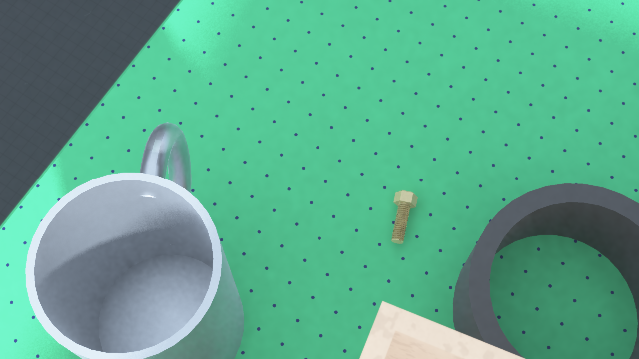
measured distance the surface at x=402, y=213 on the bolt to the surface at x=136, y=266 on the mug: 5 inches
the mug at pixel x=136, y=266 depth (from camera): 16.8 inches
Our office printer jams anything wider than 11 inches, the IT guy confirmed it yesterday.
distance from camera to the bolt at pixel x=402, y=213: 17 inches
